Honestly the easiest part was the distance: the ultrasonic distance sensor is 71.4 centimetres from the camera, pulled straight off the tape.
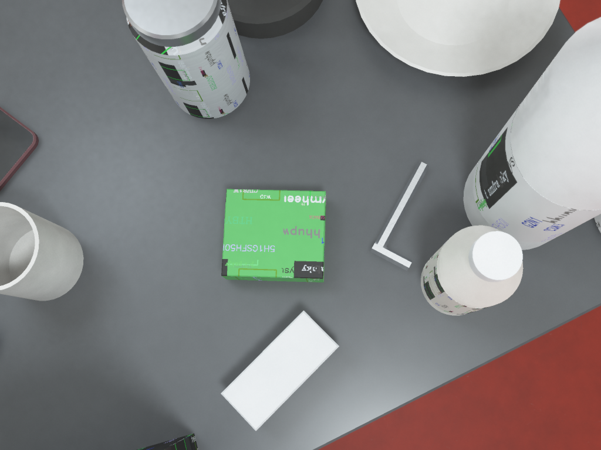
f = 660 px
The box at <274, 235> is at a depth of 53.3 centimetres.
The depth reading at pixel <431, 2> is 59.2 centimetres.
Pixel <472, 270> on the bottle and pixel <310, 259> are 15.4 centimetres apart.
